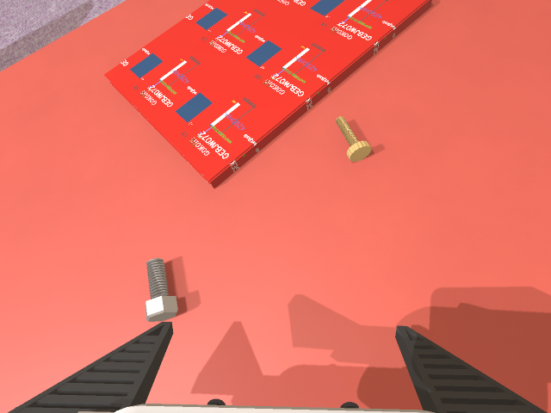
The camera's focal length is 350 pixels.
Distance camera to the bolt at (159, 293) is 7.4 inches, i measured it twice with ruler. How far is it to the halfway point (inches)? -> 3.7 inches.
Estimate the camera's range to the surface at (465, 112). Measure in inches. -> 8.7 inches.
